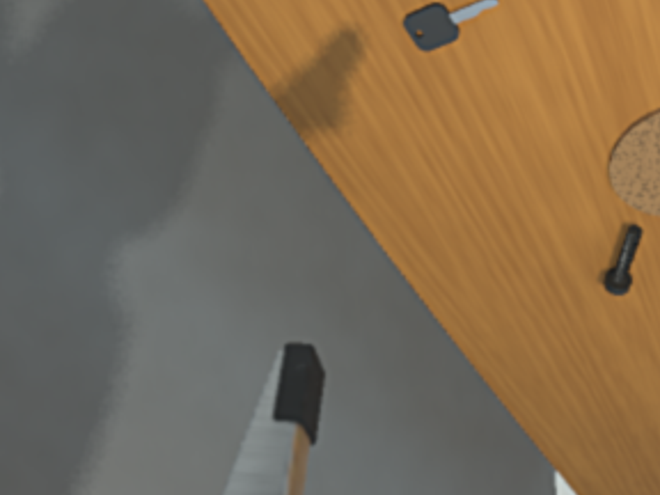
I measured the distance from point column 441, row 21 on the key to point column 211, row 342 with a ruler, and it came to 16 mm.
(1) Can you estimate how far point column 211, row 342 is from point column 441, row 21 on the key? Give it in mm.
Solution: It looks closer to 418 mm, so I'd double-check that 16 mm.
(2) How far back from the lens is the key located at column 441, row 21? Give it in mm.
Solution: 333 mm
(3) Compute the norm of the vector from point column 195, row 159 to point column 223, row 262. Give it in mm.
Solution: 103 mm
